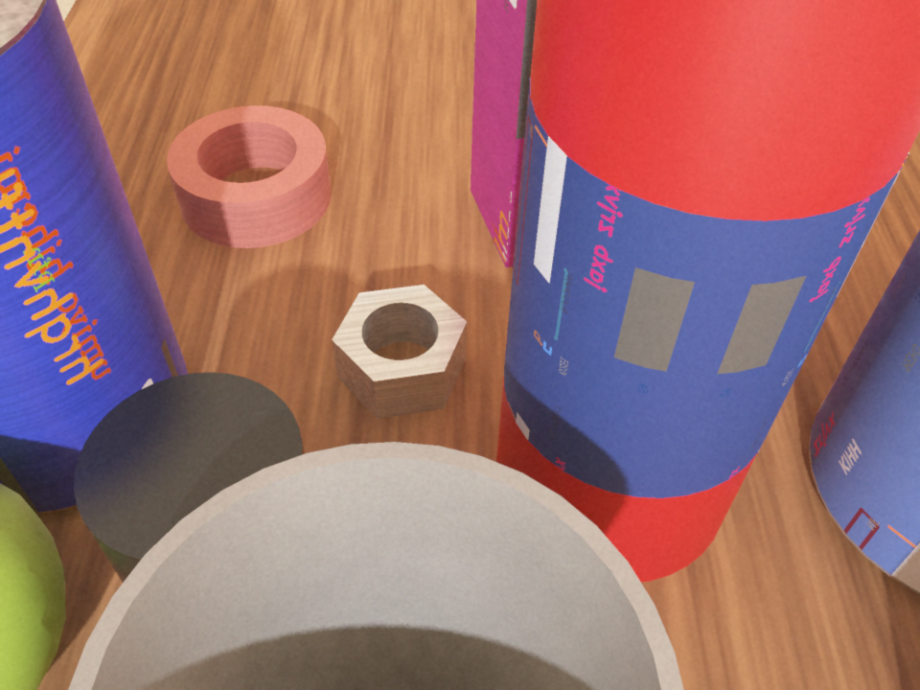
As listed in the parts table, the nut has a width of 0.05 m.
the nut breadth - 0.05 m
